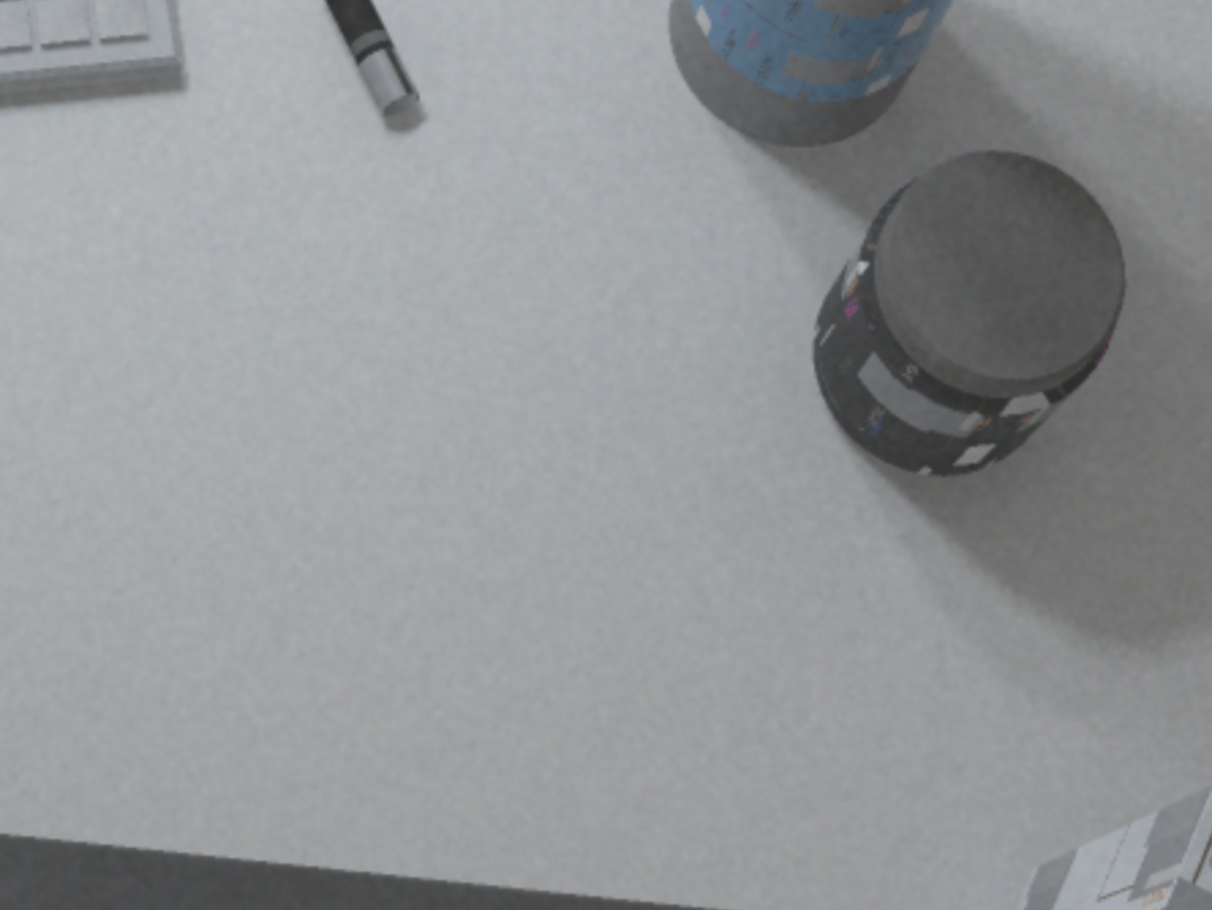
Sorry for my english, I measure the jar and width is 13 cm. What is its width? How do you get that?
Actual size ≈ 13.0 cm (given)
There's nothing to calculate: the width is 13.0 cm.
